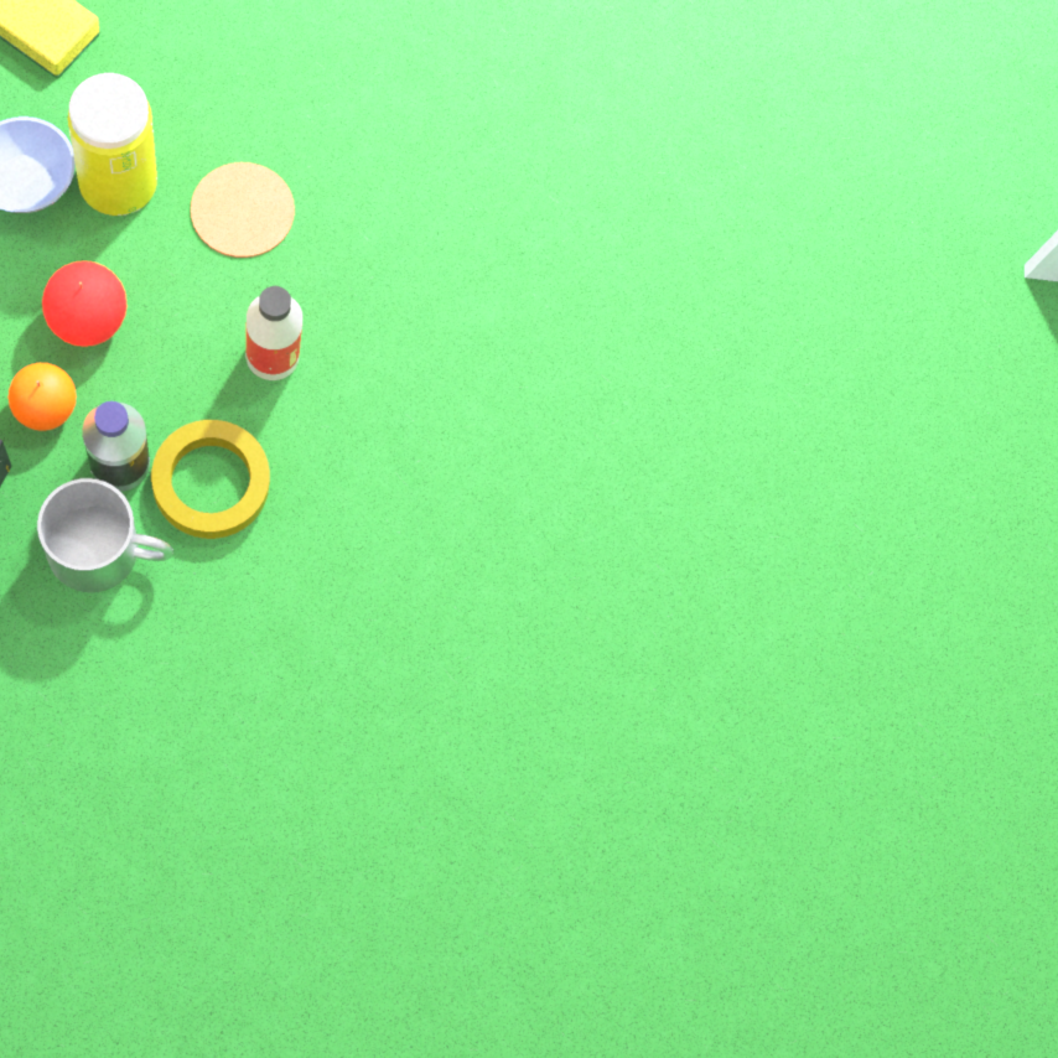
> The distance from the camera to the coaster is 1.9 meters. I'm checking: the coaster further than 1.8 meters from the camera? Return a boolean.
true
